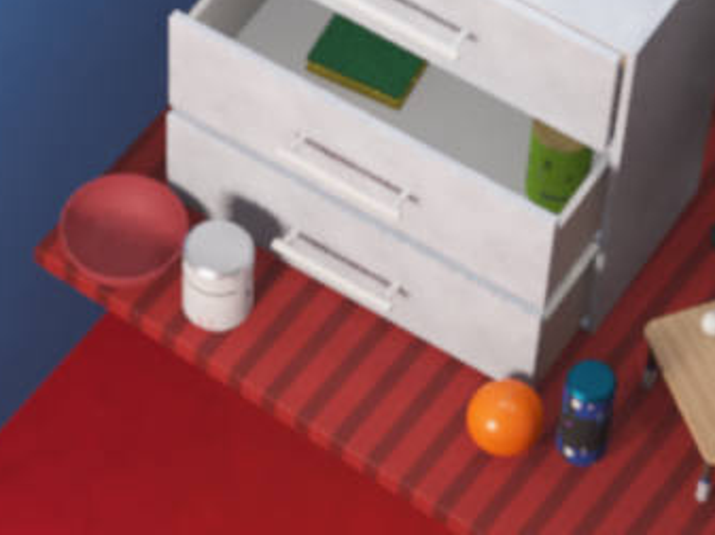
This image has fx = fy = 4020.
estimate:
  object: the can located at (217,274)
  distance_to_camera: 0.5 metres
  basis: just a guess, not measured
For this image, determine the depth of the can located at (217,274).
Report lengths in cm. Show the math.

Actual size ≈ 7.1 cm
Edge pixels: (183, 275), (251, 275)
Size in pixels = 251 - 183 = 68 px
Distance from the camera = focal length · actual size / size in pixels = 4020 · 7.1 / 68 = 419.7 cm
